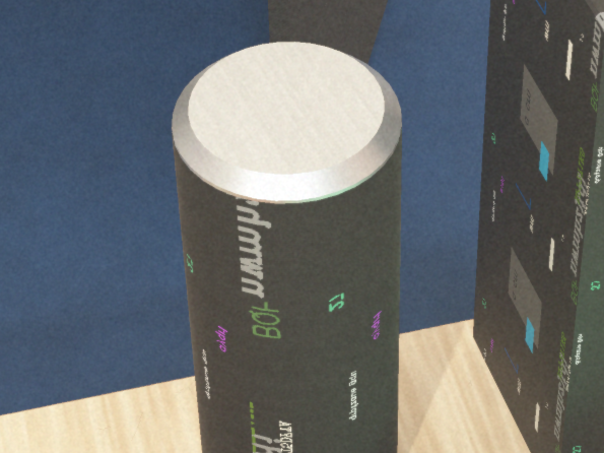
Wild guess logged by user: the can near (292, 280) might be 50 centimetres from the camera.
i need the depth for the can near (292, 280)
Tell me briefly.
Close to 47.2 centimetres.
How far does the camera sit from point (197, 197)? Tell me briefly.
Somewhere near 46.6 centimetres.
